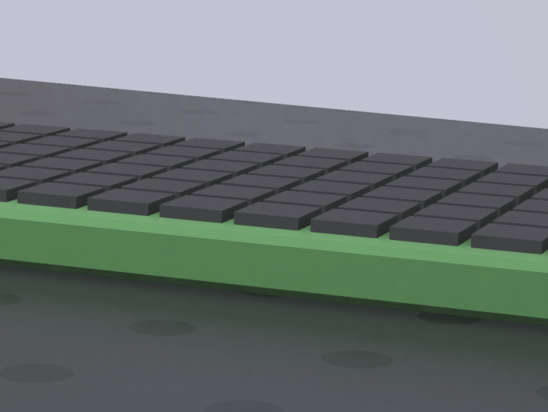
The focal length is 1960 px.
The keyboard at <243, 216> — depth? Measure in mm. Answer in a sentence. The camera sees the keyboard at <243, 216> at a depth of 456 mm.
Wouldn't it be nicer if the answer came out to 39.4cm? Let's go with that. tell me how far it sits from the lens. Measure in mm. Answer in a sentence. Along the camera's viewing axis, the keyboard at <243, 216> is 456 mm out.
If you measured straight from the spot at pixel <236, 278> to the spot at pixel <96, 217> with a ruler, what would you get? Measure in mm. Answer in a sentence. A straight line from the spot at pixel <236, 278> to the spot at pixel <96, 217> would be 38 mm long.
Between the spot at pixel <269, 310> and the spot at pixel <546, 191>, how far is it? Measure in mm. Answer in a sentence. In the real scene, the spot at pixel <546, 191> and the spot at pixel <269, 310> are separated by 100 mm, point to point.
